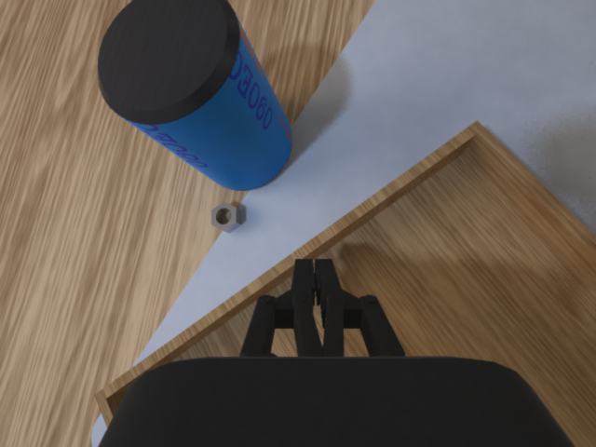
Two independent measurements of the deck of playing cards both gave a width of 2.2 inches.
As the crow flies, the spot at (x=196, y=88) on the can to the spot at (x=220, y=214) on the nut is 4.6 inches.
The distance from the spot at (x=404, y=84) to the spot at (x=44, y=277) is 12.9 inches.
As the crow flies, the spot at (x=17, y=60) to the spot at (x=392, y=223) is 16 inches.
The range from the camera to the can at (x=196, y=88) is 5.4 inches.
